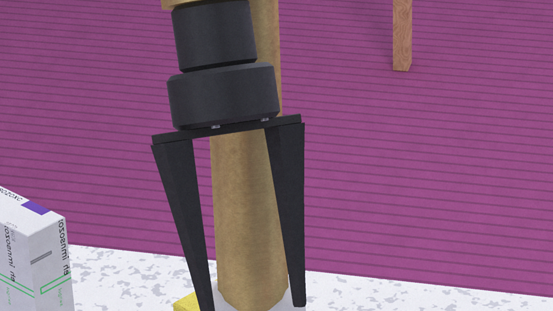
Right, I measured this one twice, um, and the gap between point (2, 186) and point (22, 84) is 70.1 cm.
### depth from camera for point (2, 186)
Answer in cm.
496.3 centimetres.

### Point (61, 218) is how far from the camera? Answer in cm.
193 centimetres.

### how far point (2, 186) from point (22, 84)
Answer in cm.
70.1 centimetres.

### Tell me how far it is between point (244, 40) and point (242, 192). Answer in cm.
41.9 centimetres.

